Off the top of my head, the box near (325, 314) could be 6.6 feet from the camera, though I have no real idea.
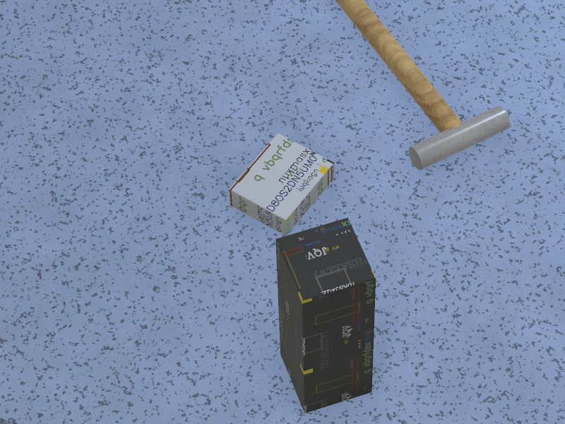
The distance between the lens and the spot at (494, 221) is 6.2 feet.
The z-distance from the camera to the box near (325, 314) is 5.4 feet.
